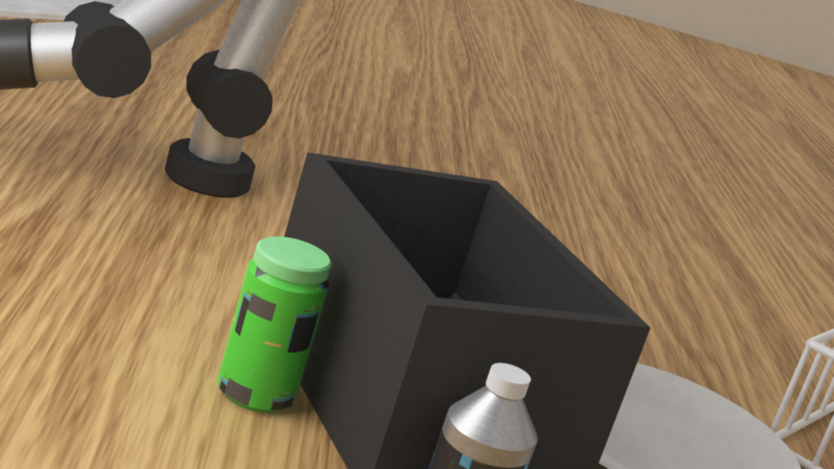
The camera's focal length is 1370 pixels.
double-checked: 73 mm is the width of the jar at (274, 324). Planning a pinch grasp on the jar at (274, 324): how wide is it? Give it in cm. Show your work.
Actual span = 7.3 cm (your figure)
So the width is 7.3 cm.
